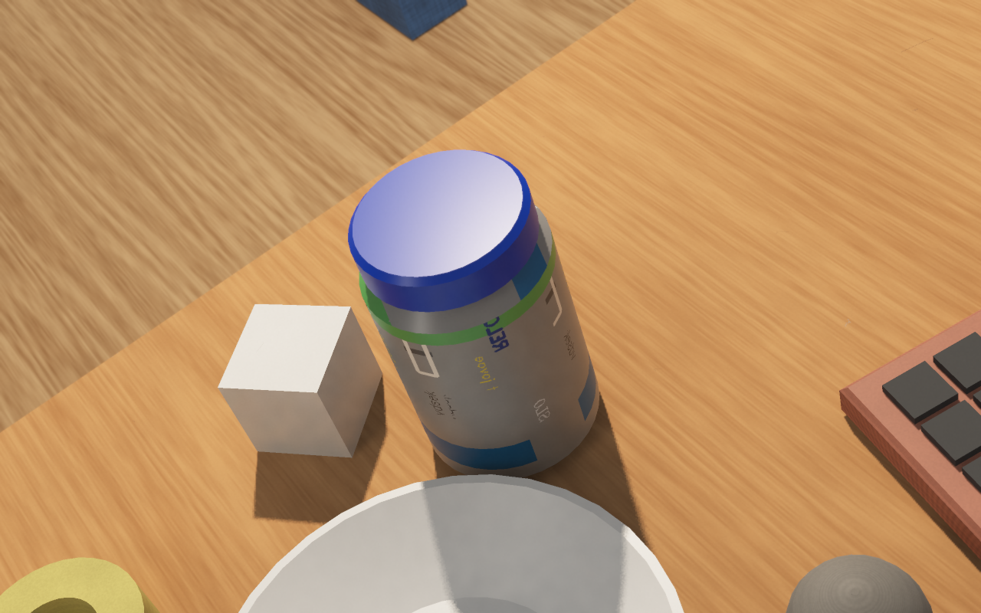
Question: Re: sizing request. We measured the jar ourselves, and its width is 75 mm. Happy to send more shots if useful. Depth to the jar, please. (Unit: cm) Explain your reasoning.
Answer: True span ~ 7.5 cm, as given
Edge pixels: (385, 345), (567, 285)
Span in pixels = sqrt((567 - 385)**2 + (345 - 285)**2) = 192 px
Focal length ~ 1440 px
Distance = focal length * true span / span in pixels = 1440 * 7.5 / 192 = 56.2 cm
